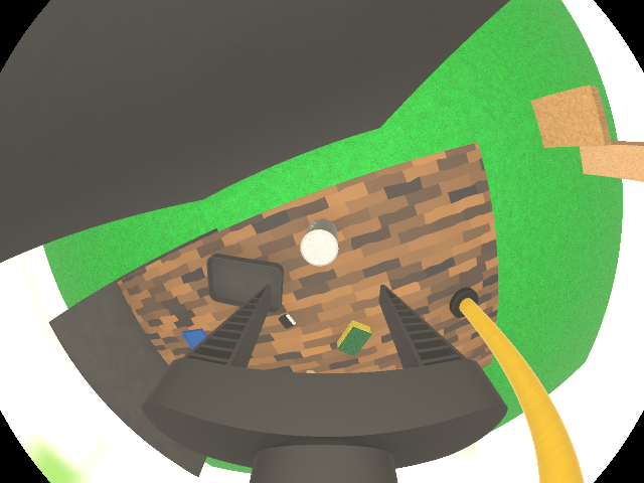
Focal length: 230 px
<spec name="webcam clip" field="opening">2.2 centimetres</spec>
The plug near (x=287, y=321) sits 55.9 centimetres from the camera.
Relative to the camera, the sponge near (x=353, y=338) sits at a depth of 53.6 centimetres.
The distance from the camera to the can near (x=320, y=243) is 38.3 centimetres.
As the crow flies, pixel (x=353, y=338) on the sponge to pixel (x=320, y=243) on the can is 30 centimetres.
